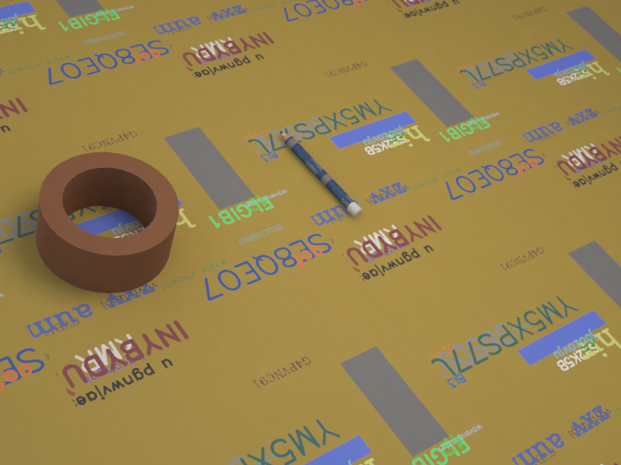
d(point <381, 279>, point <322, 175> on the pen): 4.7 inches.
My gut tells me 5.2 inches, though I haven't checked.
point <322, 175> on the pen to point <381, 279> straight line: 4.7 inches.
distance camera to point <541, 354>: 37.9 inches.
